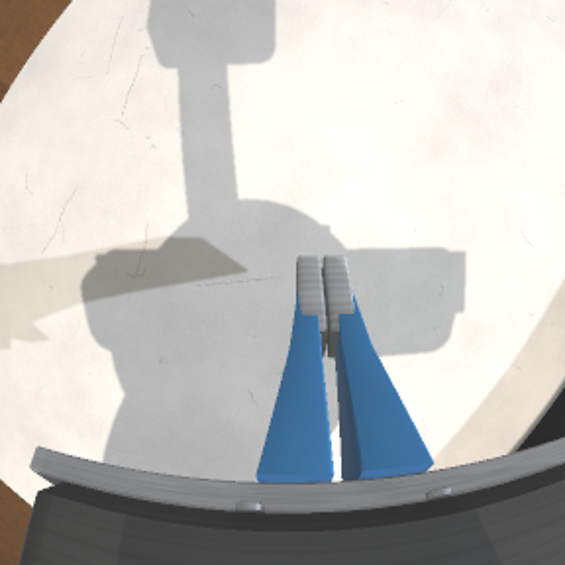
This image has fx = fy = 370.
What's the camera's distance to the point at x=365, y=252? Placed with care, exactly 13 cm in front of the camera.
13 cm
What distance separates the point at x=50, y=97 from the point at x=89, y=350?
10.7 cm
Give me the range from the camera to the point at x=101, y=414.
14.2 cm
